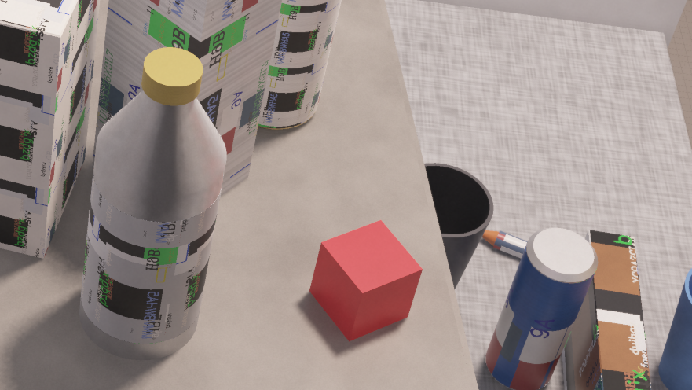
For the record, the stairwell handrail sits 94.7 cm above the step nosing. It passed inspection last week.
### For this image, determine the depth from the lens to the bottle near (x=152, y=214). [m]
0.867 m

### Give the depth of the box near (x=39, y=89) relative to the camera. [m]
0.898 m

